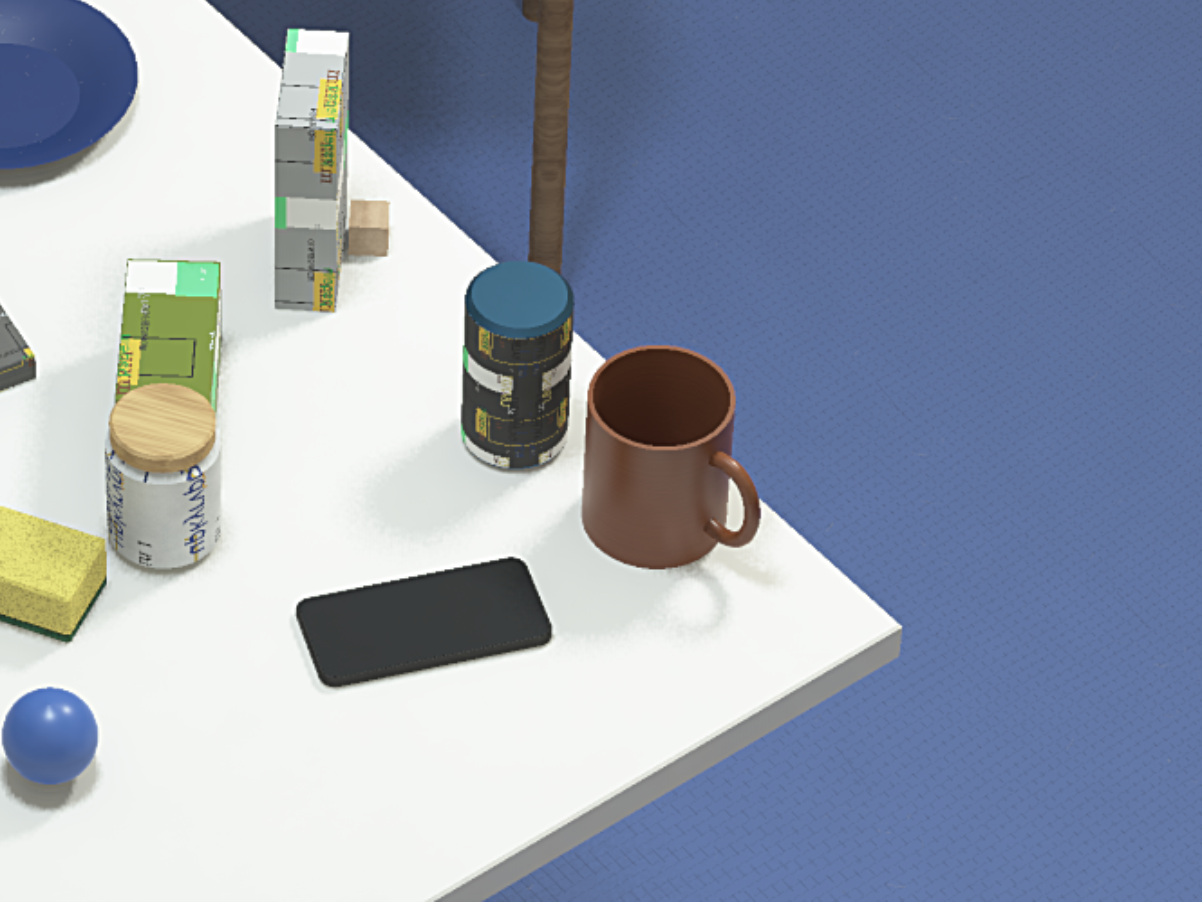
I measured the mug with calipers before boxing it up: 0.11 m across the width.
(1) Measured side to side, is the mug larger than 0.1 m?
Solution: Yes.
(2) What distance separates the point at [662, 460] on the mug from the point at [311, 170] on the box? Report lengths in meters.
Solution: About 0.38 m.
